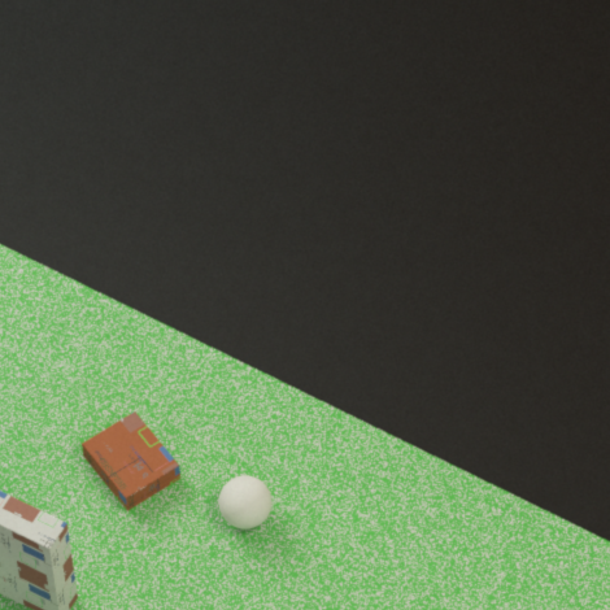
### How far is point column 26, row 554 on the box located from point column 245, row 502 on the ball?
0.26 m.

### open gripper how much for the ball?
0.06 m.

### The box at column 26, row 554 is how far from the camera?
4.44 m.

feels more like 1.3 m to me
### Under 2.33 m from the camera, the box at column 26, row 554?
No.

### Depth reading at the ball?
4.53 m.

